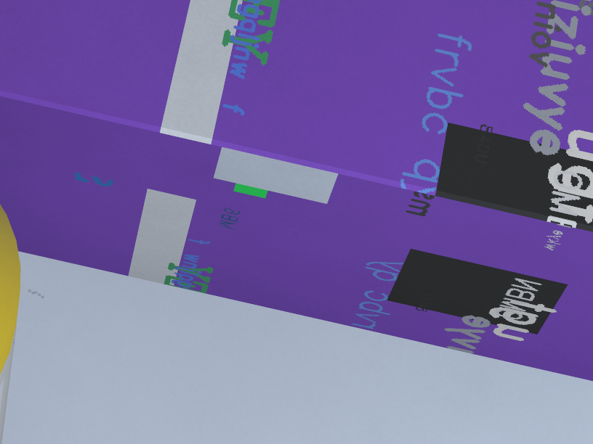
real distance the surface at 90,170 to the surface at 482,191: 78 mm
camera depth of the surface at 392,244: 493 mm
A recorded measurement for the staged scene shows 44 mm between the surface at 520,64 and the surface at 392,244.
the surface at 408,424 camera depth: 523 mm
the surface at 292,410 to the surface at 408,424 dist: 25 mm
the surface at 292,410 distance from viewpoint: 520 mm
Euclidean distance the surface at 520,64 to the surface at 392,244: 44 mm
